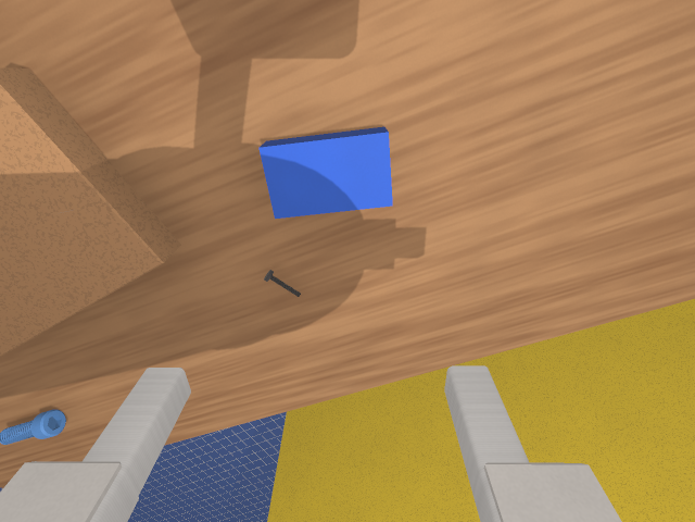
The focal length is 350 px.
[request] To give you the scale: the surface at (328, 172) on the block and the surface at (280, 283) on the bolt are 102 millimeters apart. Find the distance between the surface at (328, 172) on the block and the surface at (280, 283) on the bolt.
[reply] I get 102 millimeters.
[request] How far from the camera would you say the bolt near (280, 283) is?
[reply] The depth is 279 millimeters.
